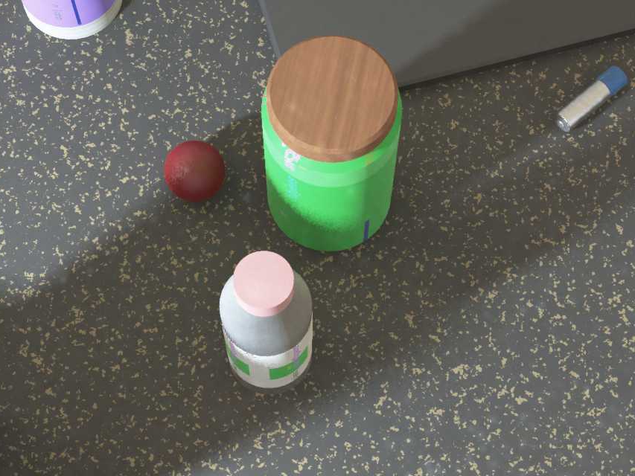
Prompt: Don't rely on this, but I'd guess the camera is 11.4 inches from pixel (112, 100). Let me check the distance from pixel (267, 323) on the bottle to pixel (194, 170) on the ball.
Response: 5.7 inches

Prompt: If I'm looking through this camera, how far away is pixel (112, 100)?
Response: 35.6 inches

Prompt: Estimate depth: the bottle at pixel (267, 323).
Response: 29.1 inches

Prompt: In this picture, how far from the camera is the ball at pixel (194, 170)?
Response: 33.4 inches

